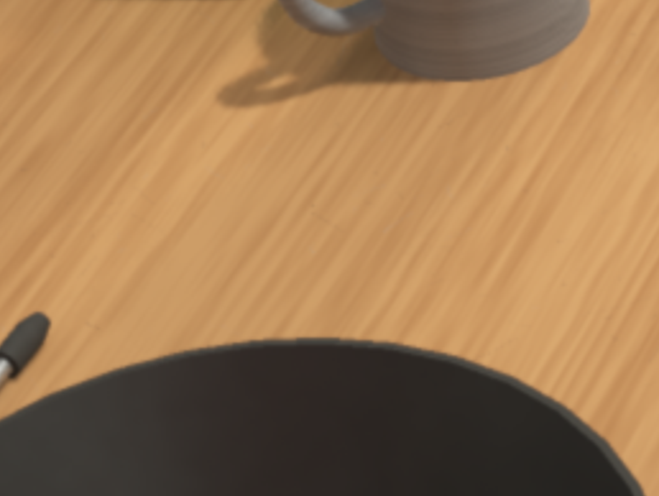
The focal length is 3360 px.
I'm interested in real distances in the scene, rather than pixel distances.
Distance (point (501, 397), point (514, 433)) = 1.1 cm
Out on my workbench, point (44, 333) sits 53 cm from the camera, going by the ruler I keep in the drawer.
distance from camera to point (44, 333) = 53 cm
